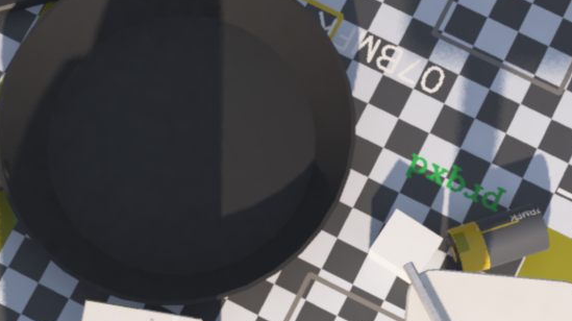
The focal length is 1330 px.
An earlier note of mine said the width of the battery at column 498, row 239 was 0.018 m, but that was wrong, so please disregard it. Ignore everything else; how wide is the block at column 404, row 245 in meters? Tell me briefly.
It's about 0.036 m across.
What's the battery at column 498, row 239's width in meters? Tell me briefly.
Roughly 0.032 m.
